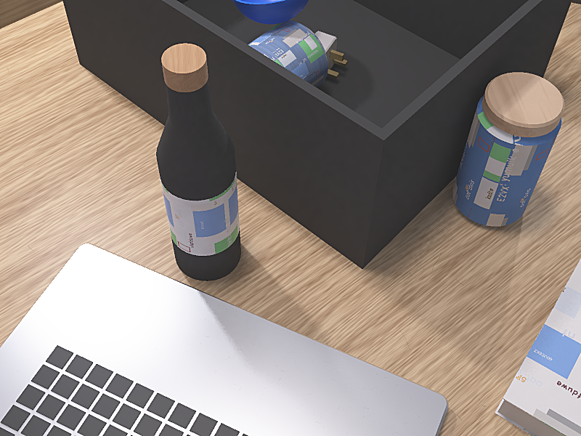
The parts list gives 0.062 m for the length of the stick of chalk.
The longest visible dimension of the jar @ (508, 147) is 0.145 m.
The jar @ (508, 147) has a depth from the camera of 0.628 m.
